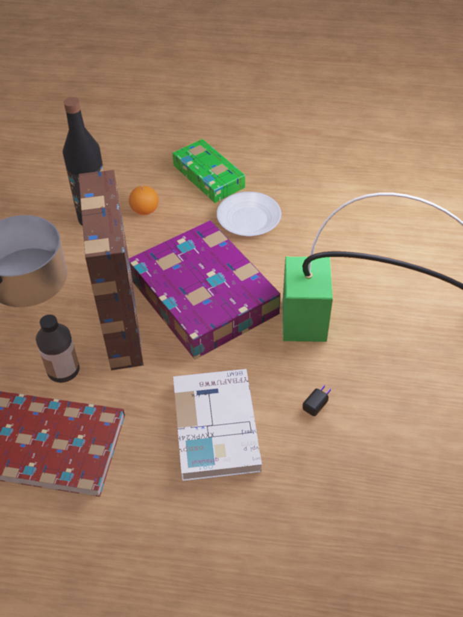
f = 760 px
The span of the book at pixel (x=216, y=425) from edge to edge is 0.13 m.
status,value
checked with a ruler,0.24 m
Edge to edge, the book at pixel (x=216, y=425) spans 0.24 m.
